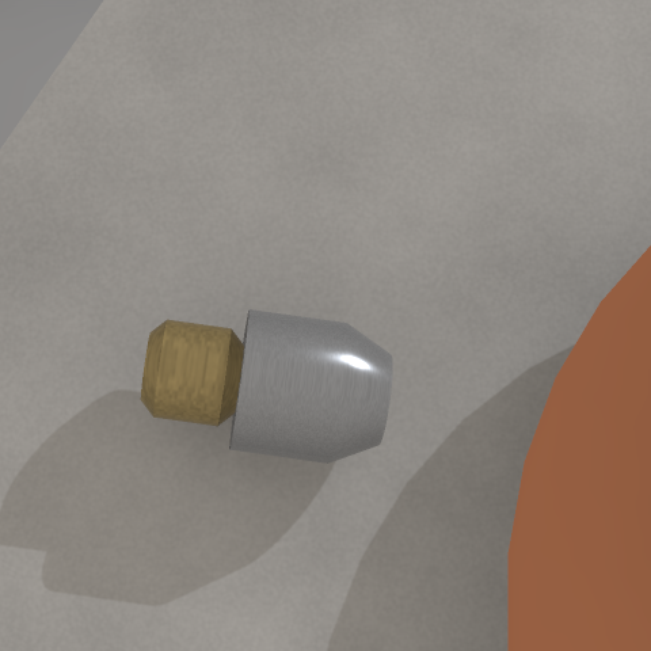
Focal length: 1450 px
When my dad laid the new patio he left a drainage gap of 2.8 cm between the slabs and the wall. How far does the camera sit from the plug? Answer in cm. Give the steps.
Real span ~ 2.0 cm
Opposite edges: (257, 453), (276, 314)
Span in the image = sqrt((276 - 257)**2 + (453 - 314)**2) = 140 px
Depth = focal length * real span / span in the image = 1450 * 2.0 / 140 = 20.7 cm
